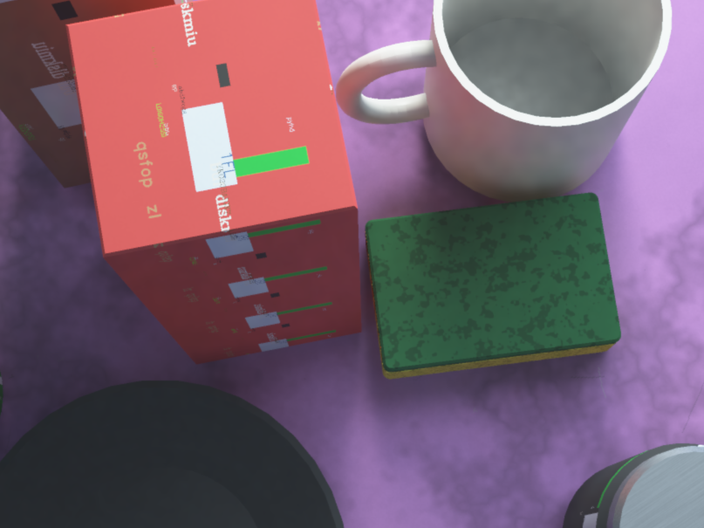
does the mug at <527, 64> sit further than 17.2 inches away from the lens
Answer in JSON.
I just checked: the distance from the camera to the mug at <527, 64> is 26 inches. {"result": true}
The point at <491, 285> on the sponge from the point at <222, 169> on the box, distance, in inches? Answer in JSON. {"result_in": 8.7}
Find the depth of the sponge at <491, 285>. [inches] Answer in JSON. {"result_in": 24}
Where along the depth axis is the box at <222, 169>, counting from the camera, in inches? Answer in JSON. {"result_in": 16.4}
